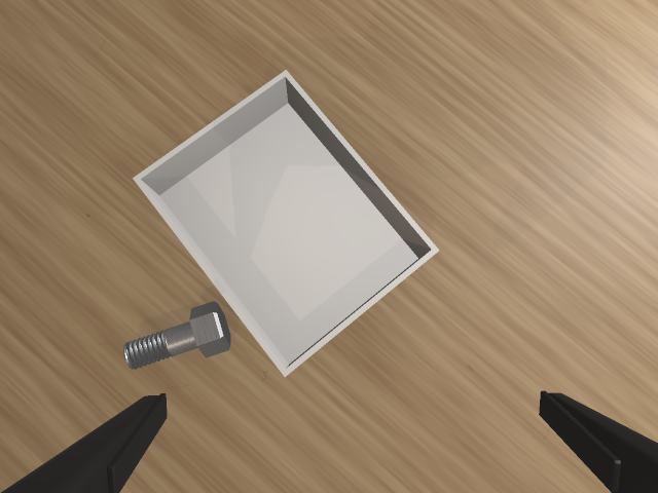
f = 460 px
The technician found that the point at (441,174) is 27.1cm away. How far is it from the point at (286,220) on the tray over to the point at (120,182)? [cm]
9.7cm
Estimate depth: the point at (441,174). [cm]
27.1cm
